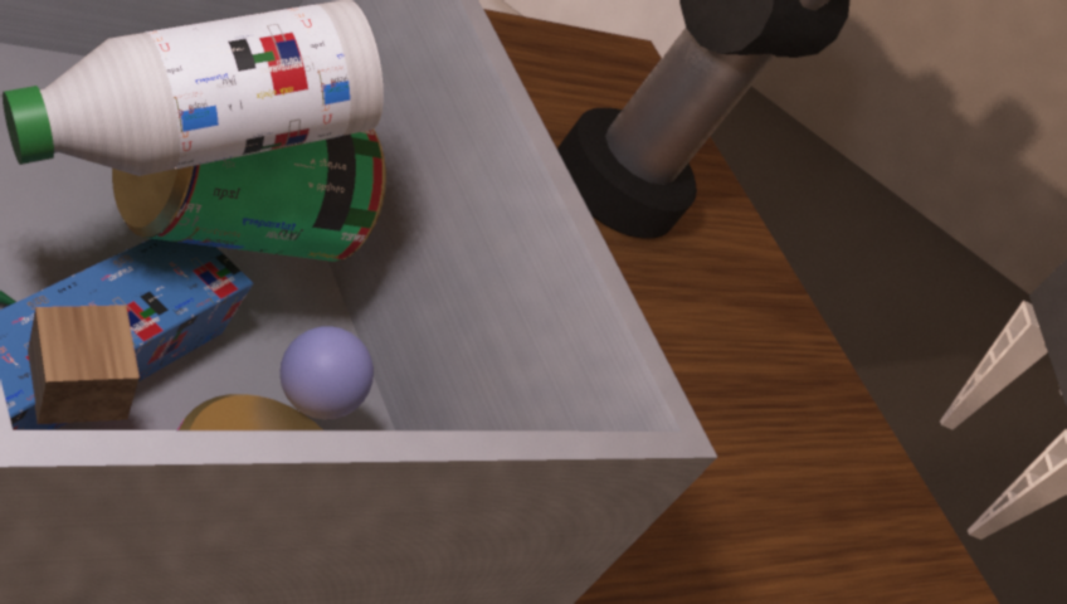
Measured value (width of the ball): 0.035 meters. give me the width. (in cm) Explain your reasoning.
Real size ≈ 3.5 cm (your figure)
So the width is 3.5 cm.
